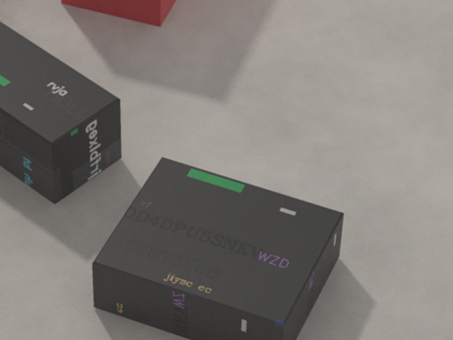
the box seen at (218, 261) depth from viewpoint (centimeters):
72
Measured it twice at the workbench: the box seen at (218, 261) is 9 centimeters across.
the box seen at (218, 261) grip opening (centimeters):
9
